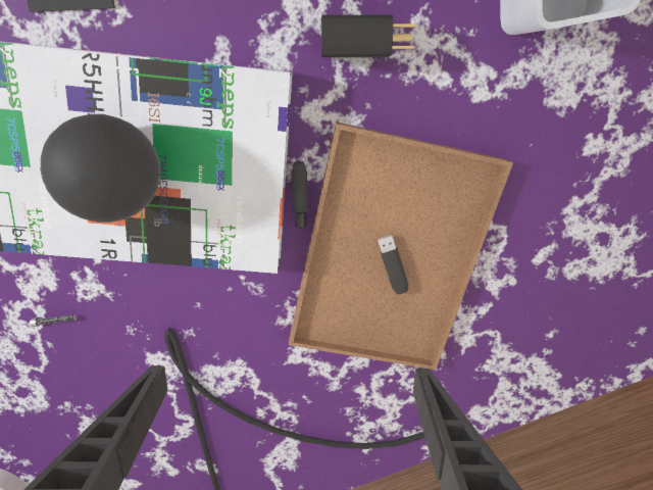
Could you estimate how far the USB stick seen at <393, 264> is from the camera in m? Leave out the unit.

0.359

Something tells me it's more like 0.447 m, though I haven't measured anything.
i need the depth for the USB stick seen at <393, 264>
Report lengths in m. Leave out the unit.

0.359

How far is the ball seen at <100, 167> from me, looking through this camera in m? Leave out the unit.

0.245

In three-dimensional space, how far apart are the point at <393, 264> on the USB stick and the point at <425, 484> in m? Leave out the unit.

1.214

